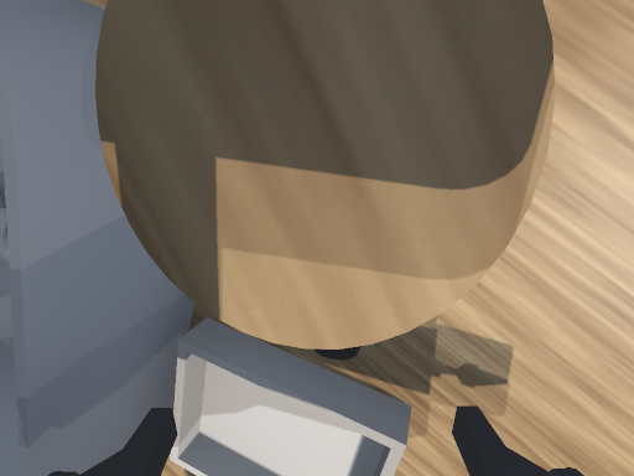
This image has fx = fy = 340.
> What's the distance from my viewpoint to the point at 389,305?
Close to 4.2 centimetres.
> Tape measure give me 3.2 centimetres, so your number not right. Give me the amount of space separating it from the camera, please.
3.2 centimetres, going by the figure you gave.
